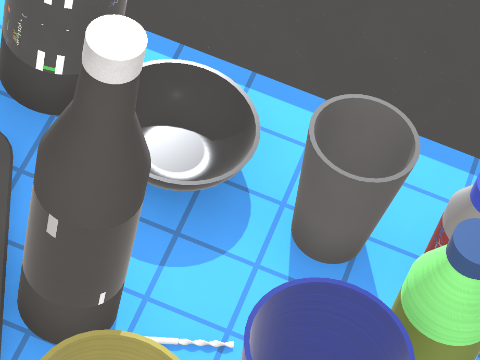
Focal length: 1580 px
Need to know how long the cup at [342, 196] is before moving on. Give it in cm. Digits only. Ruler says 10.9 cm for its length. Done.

10.9

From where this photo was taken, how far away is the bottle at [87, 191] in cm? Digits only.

80.7

